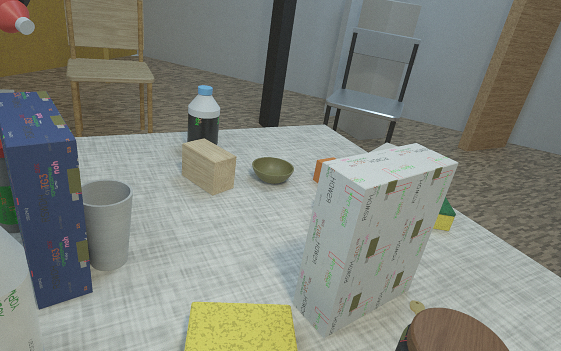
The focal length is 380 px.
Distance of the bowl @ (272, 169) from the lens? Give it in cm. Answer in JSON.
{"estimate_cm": 80.6}
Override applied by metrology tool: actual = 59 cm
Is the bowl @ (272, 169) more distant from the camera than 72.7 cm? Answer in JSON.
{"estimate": false}
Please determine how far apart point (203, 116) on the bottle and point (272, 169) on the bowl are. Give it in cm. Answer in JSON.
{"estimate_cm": 13.4}
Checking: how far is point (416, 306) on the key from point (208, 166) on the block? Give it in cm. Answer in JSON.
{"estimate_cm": 29.3}
